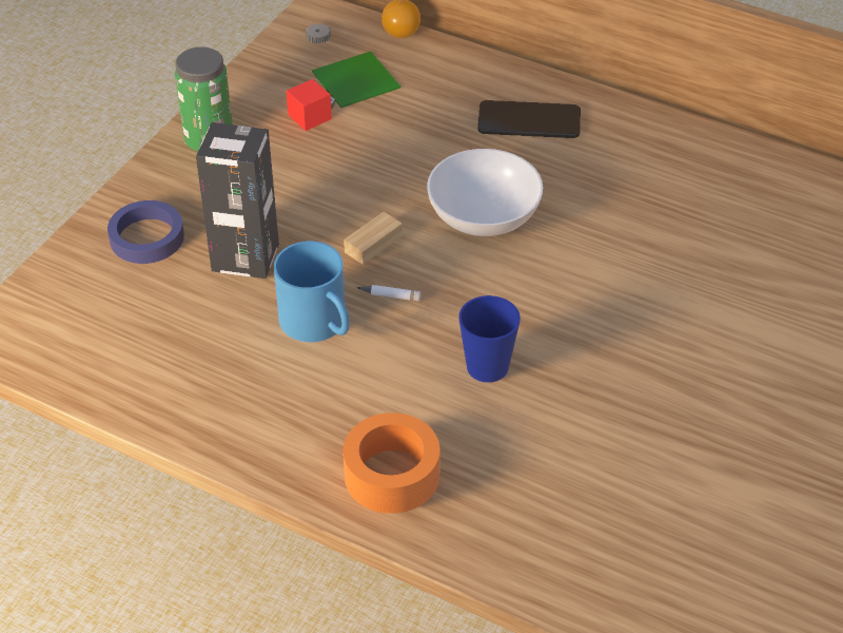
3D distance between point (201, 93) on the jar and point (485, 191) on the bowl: 1.4 feet
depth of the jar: 7.4 feet
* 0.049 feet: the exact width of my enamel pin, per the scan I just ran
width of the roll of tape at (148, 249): 0.3 feet
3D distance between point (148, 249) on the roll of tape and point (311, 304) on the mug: 0.9 feet
